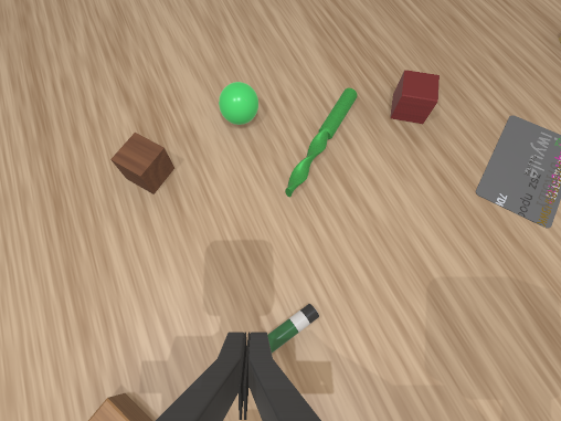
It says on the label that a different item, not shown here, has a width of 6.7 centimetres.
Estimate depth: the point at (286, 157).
The distance from the camera to the point at (286, 157) is 25.7 centimetres.
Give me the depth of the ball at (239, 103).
Seen from the camera, the ball at (239, 103) lies at a depth of 24.2 centimetres.
